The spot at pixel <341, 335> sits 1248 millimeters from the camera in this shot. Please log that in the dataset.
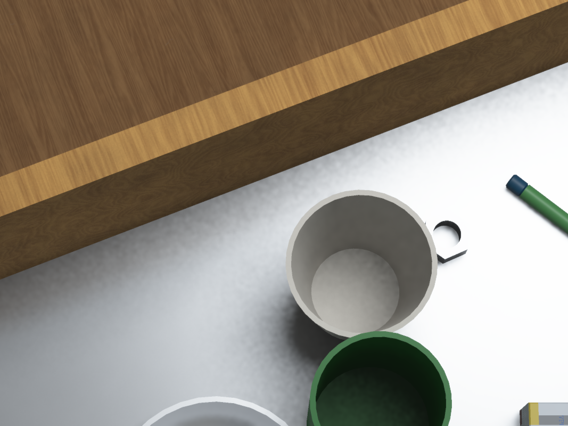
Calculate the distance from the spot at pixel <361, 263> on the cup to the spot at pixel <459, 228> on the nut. 83 millimeters
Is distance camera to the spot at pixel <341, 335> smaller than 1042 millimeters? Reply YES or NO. NO
